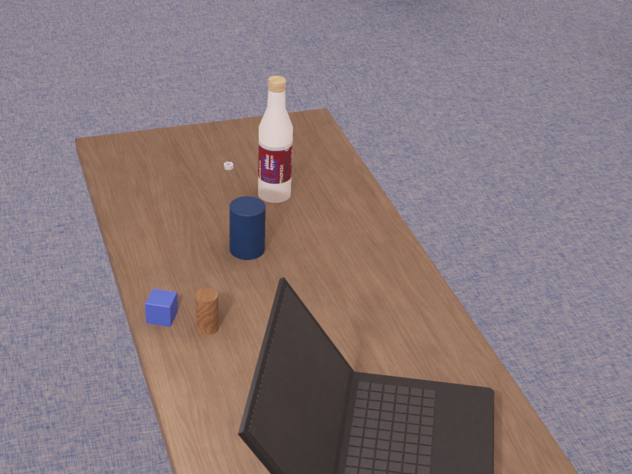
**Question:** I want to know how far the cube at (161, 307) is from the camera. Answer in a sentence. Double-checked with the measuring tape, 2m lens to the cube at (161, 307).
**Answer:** The distance from the camera to the cube at (161, 307) is 2m.

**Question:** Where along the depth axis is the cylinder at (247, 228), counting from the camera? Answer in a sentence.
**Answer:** Along the camera's viewing axis, the cylinder at (247, 228) is 2.15m out.

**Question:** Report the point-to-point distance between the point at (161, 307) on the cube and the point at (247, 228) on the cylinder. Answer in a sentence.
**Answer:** From the point at (161, 307) on the cube to the point at (247, 228) on the cylinder it is 0.25m.

